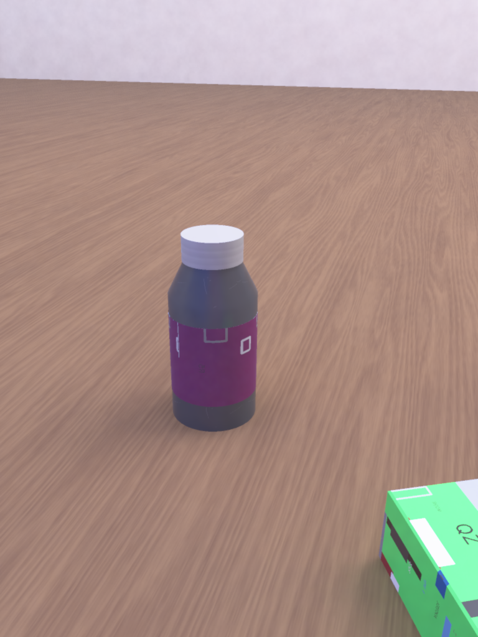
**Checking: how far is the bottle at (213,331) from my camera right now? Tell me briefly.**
28.4cm or so.

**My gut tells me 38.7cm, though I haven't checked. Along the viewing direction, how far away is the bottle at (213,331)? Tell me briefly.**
The camera is 28.4cm from the bottle at (213,331).

